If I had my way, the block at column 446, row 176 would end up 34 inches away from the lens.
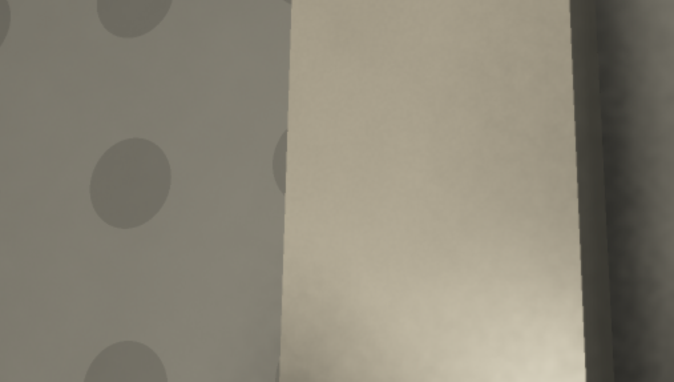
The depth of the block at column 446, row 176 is 6.6 inches.
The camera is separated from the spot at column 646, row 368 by 8.2 inches.
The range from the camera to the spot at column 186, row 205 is 10.3 inches.
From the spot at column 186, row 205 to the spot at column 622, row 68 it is 4.9 inches.
